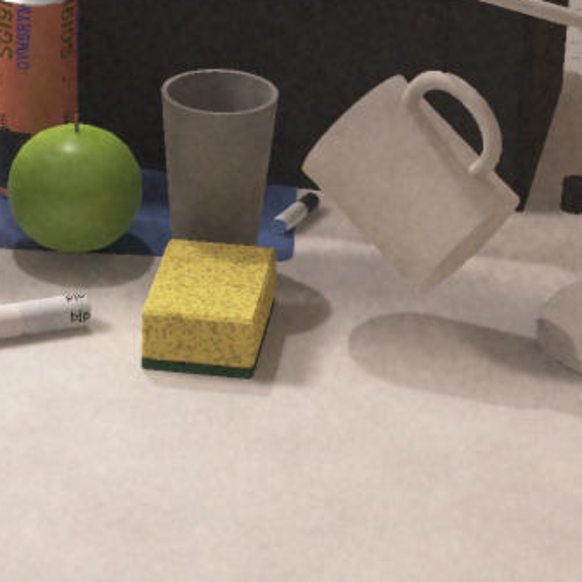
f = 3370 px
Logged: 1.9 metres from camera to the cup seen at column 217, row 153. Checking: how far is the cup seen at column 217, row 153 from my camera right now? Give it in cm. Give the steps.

Distance ≈ 190.0 cm (from the question)
No estimate is needed, so the answer is 190.0 cm.
